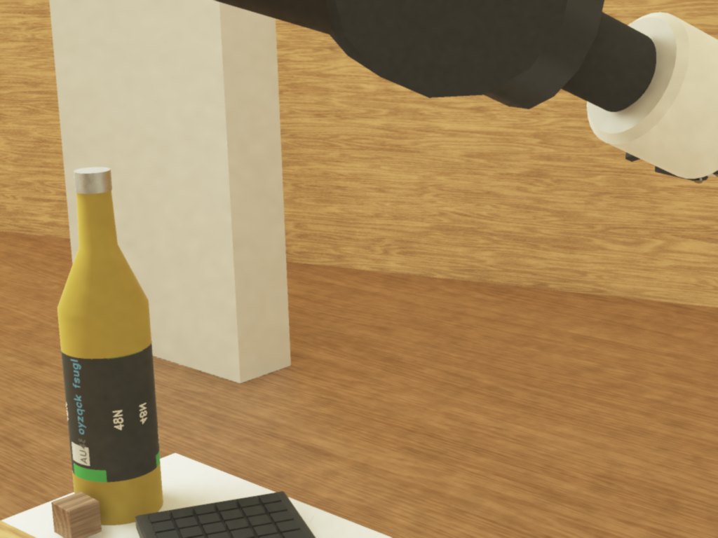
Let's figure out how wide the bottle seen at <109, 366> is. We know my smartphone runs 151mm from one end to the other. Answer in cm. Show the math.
Distance: about 105.6 cm
Edge pixels: (61, 350), (151, 342)
Size in the image = sqrt((151 - 61)^2 + (350 - 342)^2) = 90 px
Focal length: about 1260 px
Actual size = distance * size in the image / focal length = 105.6 * 90 / 1260 = 7.5 cm
